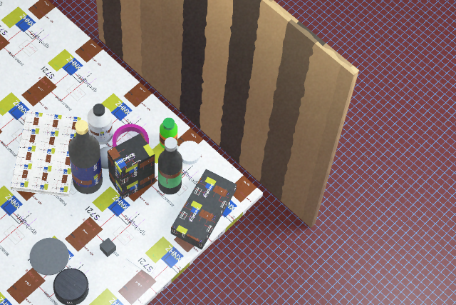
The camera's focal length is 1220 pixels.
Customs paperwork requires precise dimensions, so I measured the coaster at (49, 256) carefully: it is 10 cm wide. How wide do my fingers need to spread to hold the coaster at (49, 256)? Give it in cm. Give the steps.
True span = 10.0 cm (given)
So the width is 10.0 cm.
